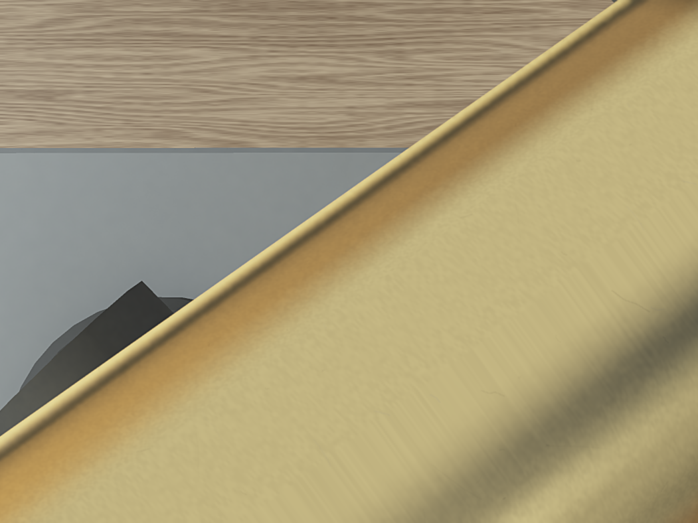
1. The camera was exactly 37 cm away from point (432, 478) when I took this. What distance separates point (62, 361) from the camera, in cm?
98 cm
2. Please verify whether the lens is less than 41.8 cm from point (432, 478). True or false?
true
